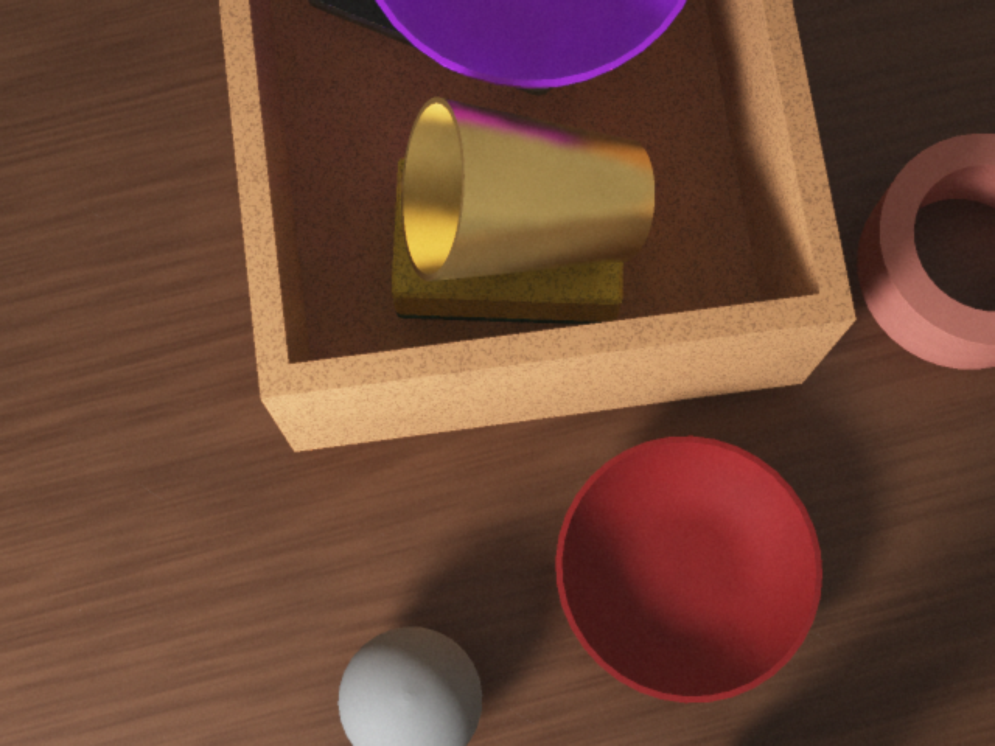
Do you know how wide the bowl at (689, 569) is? 12.6 centimeters.
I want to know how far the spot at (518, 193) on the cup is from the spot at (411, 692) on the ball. 22.5 centimeters.
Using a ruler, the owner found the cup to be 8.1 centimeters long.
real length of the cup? 8.1 centimeters.
